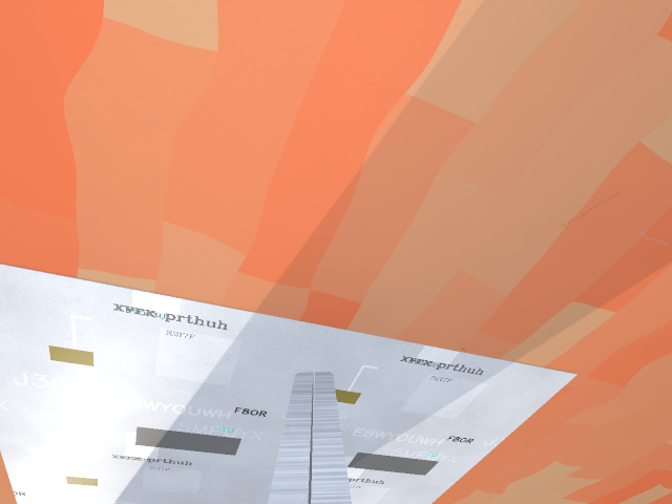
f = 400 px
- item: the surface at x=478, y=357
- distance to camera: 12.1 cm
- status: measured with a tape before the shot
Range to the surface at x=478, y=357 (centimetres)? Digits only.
12.1
